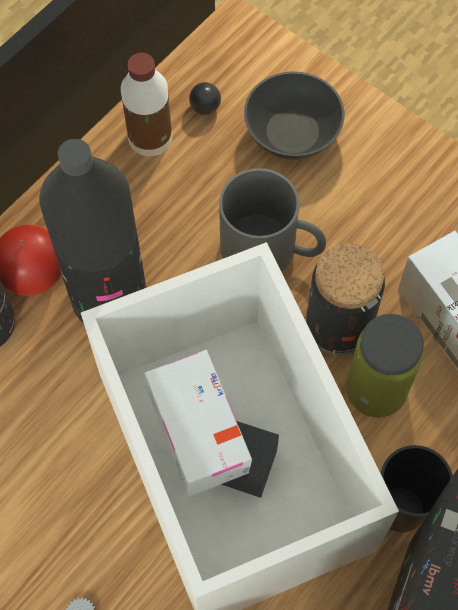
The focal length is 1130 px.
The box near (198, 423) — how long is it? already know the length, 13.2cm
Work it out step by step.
Actual size: about 13.2 cm, as given
Answer: 13.2 cm
